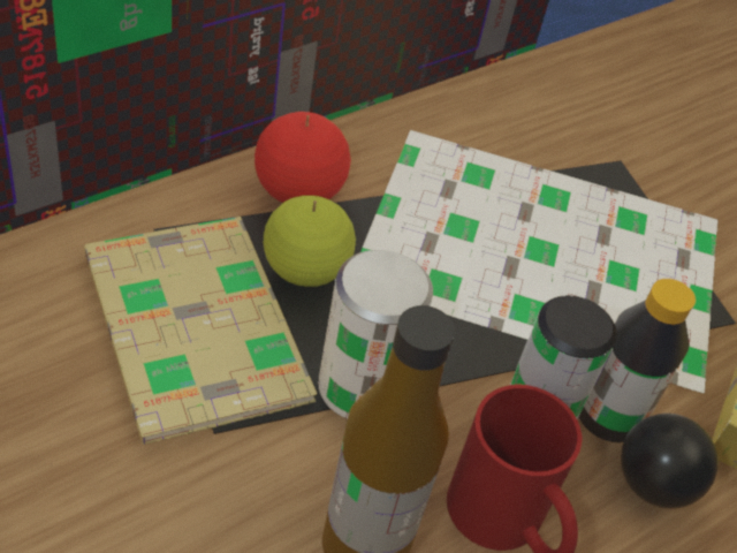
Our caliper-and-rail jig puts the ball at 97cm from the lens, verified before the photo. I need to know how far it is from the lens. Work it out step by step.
Depth ≈ 97.0 cm (from the question)
There's nothing to calculate: the depth is 97.0 cm.
